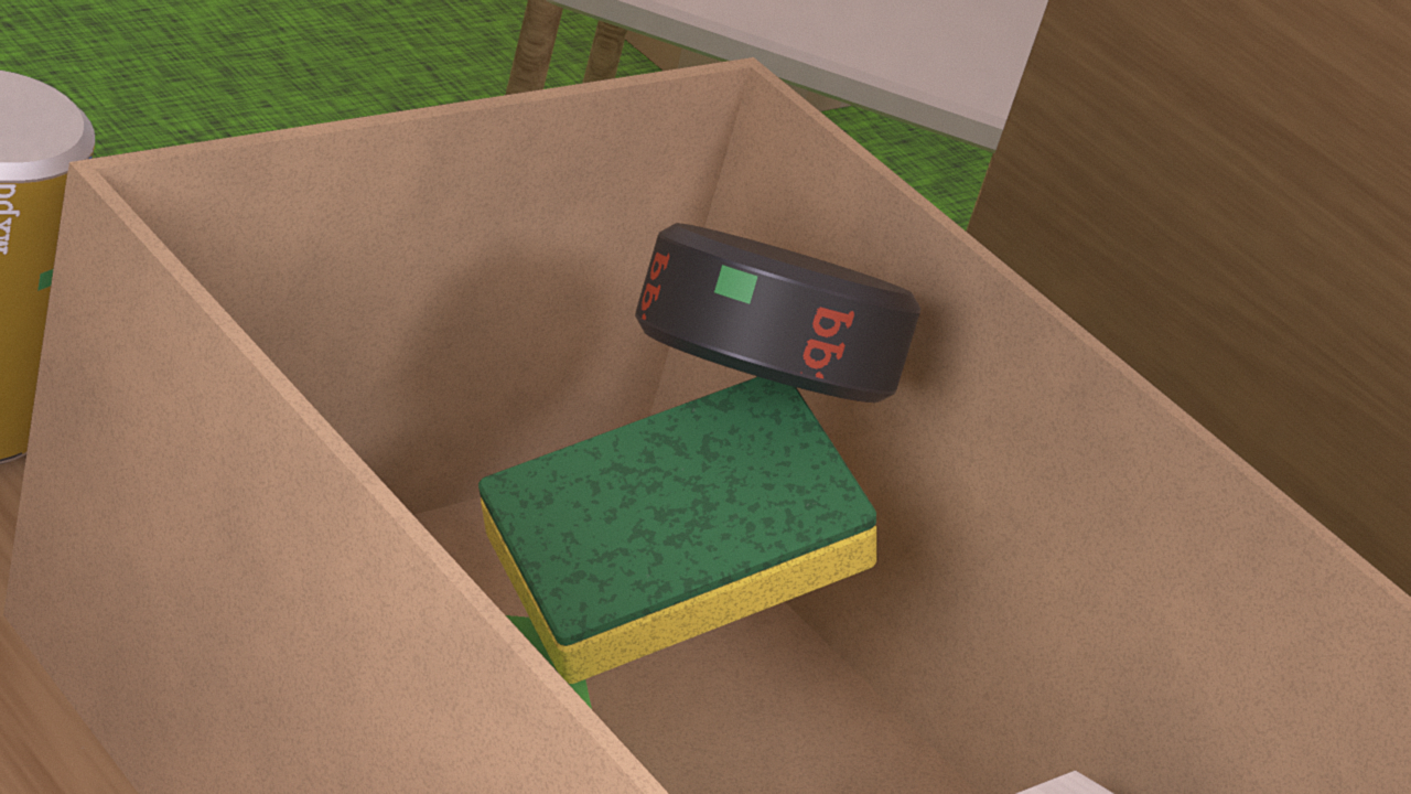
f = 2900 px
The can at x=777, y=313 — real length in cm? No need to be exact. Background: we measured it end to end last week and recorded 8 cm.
8 cm
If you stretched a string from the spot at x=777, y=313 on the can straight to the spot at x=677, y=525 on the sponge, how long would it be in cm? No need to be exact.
about 7 cm
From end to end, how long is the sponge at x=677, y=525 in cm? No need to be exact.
about 10 cm
